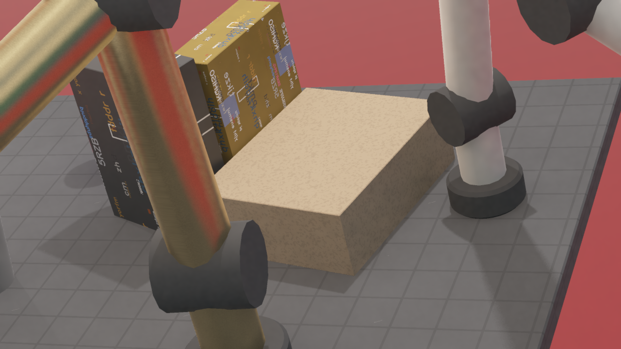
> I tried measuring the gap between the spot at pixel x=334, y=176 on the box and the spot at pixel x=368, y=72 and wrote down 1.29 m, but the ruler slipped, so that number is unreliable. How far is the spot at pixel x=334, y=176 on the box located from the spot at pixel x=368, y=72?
2.22 m
